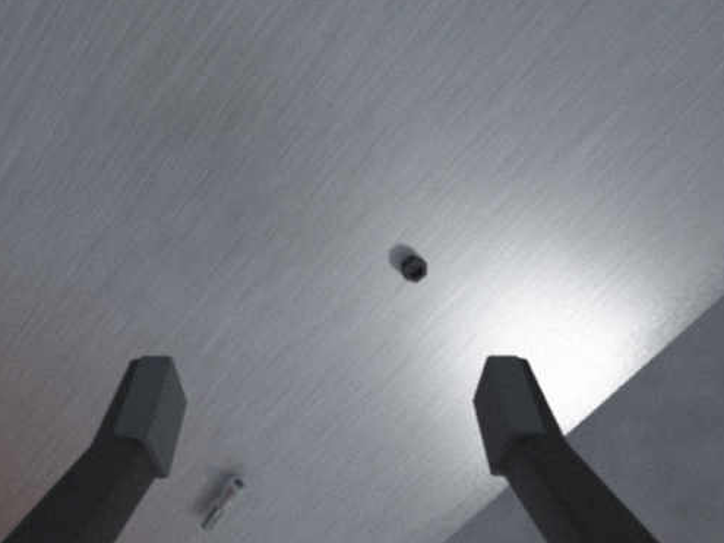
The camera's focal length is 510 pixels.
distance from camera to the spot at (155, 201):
17.6 centimeters.
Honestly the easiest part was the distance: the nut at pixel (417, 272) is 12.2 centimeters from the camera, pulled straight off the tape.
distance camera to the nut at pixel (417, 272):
12.2 centimeters.
